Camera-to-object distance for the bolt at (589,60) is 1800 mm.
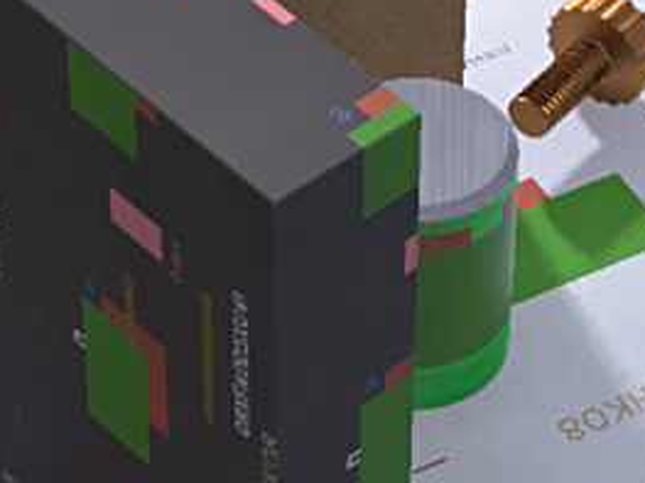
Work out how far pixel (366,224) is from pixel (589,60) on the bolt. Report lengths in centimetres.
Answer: I get 47.1 centimetres.
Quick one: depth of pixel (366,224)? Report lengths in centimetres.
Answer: 134.7 centimetres from the camera.
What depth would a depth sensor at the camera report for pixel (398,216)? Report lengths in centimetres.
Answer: The depth is 135.9 centimetres.
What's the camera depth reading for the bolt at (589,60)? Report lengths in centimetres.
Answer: From what you told me, 180 centimetres.
